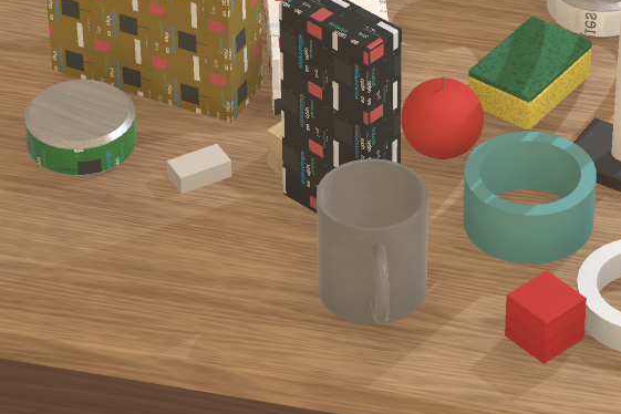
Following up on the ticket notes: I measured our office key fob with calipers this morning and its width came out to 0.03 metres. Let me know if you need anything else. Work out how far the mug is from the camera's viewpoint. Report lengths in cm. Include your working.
Real span: about 7.8 cm
Endpoints: (318, 241), (426, 241)
Span in pixels = 426 - 318 = 108 px
Focal length: about 2990 px
Distance from the camera = focal length * real span / span in pixels = 2990 * 7.8 / 108 = 215.9 cm
